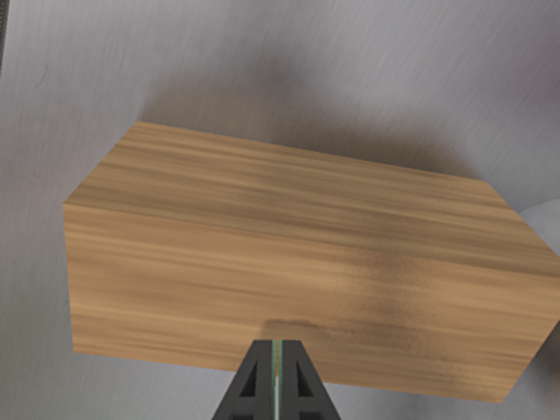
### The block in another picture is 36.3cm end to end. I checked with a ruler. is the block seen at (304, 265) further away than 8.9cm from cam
yes

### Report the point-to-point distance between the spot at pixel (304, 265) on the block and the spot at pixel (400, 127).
7.3cm

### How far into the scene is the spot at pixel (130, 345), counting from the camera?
12.2cm

